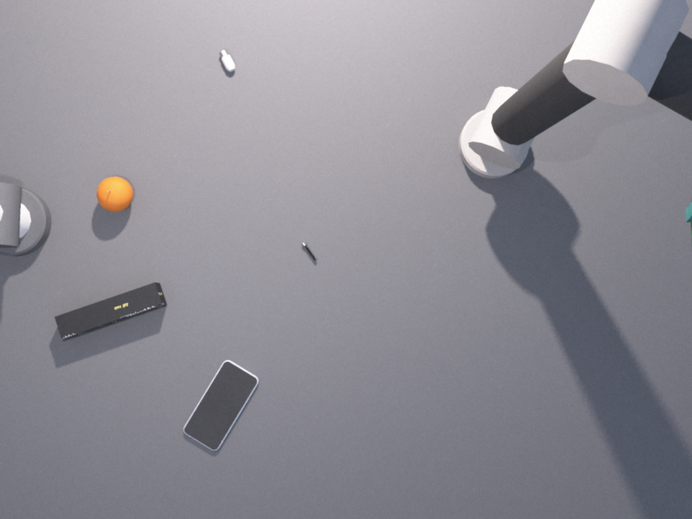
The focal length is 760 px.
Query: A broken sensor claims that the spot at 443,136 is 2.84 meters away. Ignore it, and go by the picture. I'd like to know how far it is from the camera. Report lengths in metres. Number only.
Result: 1.48
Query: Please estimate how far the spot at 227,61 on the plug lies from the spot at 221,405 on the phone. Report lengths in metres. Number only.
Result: 0.66
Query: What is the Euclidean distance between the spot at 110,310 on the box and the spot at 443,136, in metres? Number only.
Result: 0.72
